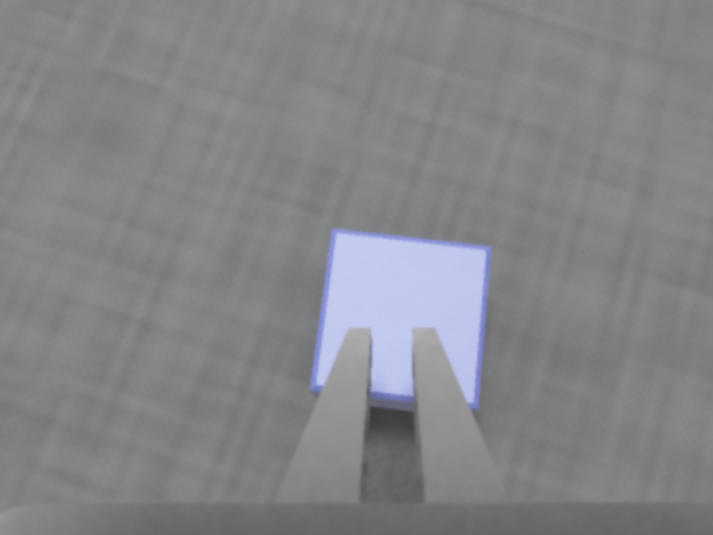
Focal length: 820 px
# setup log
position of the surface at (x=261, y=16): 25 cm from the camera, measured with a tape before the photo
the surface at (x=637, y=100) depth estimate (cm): 24
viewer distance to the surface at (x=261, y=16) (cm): 25
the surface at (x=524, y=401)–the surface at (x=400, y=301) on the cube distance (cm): 6
